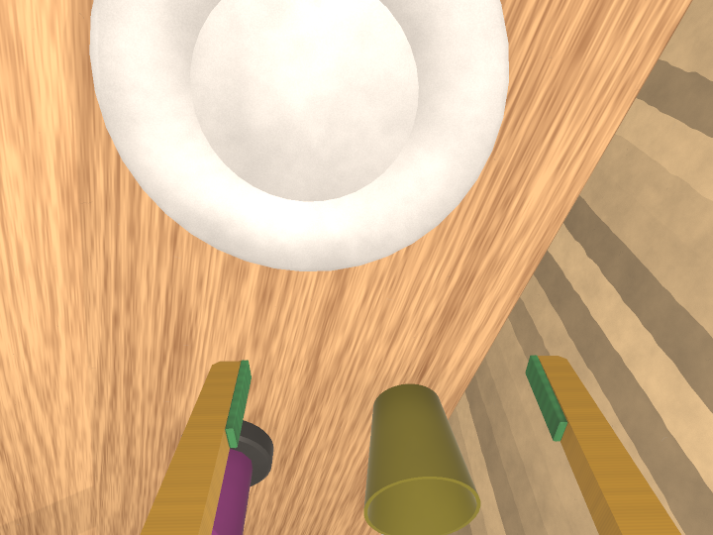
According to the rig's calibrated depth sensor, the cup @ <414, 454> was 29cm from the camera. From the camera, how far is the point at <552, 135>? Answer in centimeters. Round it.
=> 25cm
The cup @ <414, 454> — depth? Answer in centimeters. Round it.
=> 29cm
